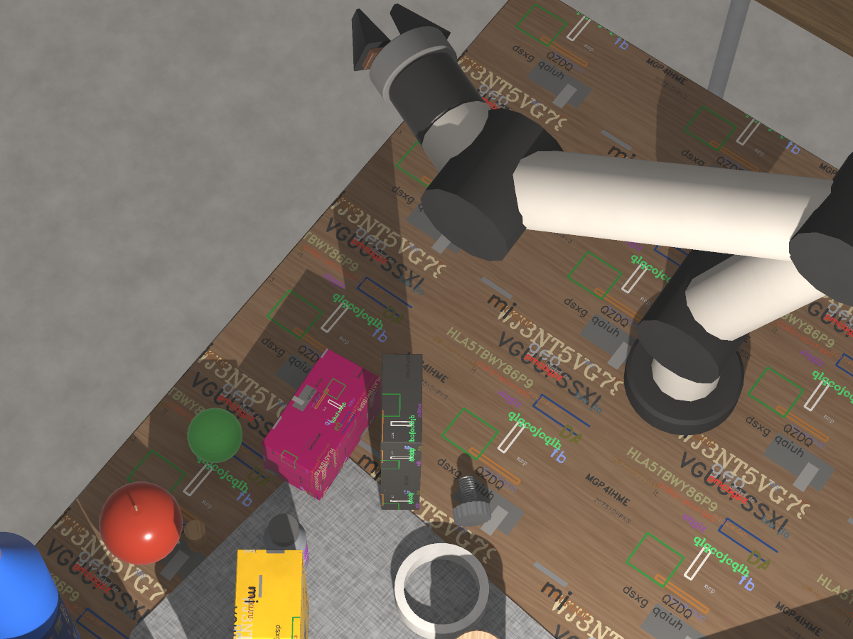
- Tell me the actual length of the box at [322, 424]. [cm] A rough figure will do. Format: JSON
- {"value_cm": 14}
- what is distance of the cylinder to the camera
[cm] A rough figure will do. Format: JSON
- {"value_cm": 200}
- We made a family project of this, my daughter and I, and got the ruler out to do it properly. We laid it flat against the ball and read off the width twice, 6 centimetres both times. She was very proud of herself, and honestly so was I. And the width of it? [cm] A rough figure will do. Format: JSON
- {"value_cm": 6}
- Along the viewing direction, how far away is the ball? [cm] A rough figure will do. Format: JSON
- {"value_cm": 222}
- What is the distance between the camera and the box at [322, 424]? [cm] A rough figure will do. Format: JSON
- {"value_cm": 220}
